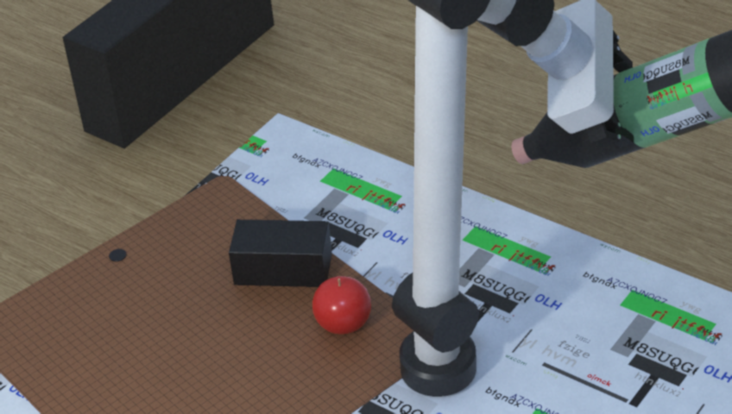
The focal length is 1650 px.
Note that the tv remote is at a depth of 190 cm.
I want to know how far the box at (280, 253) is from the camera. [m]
1.94

